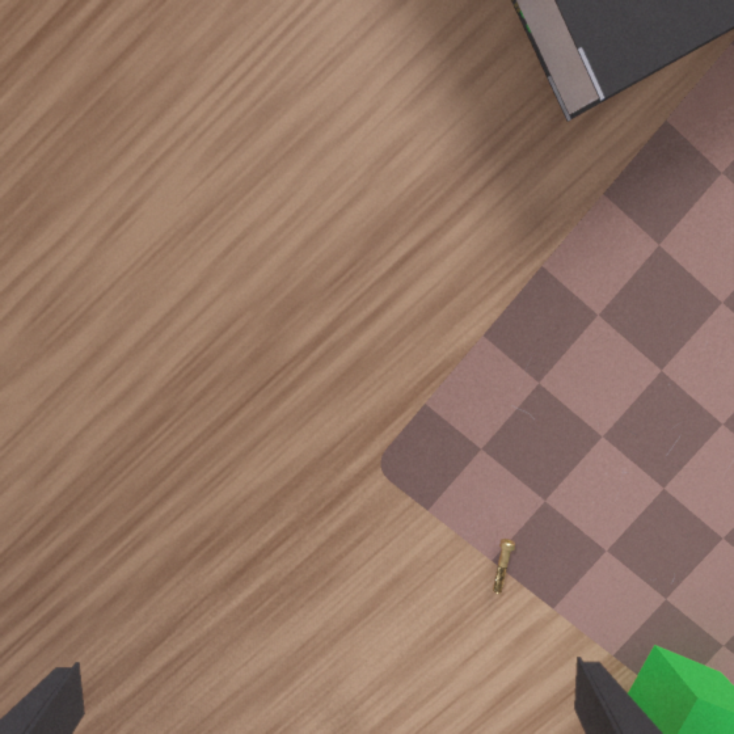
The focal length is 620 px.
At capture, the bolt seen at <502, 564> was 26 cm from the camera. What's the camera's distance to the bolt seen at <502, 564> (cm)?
26 cm
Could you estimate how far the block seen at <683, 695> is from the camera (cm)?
Roughly 24.7 cm
